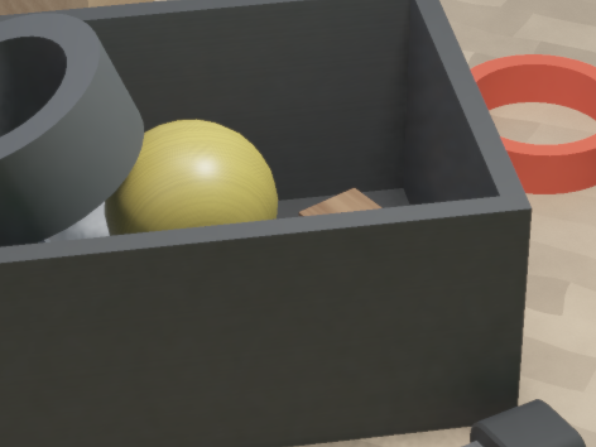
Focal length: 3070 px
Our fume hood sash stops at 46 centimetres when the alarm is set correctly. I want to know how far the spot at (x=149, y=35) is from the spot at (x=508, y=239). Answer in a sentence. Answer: The distance from the spot at (x=149, y=35) to the spot at (x=508, y=239) is 23 centimetres.
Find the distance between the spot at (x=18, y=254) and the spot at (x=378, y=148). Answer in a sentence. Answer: Measured in 3D, the distance from the spot at (x=18, y=254) to the spot at (x=378, y=148) is 29 centimetres.
